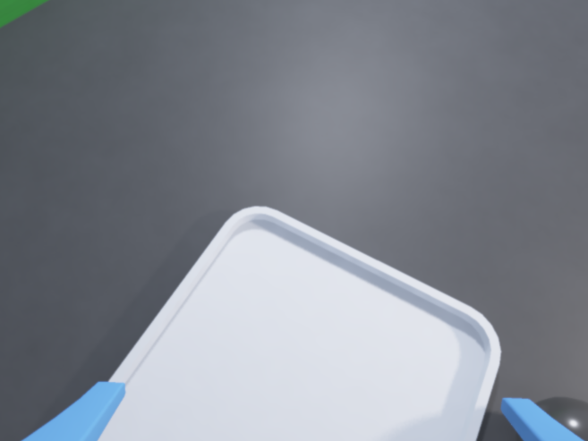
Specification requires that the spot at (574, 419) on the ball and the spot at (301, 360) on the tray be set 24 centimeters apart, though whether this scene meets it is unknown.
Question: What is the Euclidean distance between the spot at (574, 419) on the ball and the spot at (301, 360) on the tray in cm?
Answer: 18.4 centimeters

